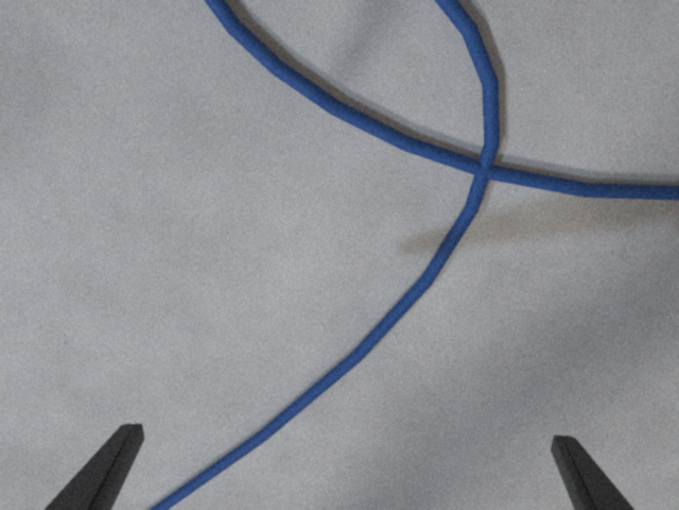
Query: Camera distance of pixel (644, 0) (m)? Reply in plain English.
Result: Approximately 0.171 metres.
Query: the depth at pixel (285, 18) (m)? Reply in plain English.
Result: The camera is 0.172 metres from pixel (285, 18).
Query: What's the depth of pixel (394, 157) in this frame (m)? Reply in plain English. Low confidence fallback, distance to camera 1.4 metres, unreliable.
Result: It's about 0.192 metres away.
